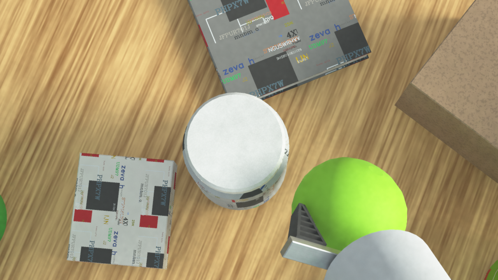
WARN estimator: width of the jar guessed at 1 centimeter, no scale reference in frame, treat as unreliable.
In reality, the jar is 7 centimeters wide.
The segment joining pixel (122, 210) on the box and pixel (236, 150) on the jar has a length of 13 centimeters.
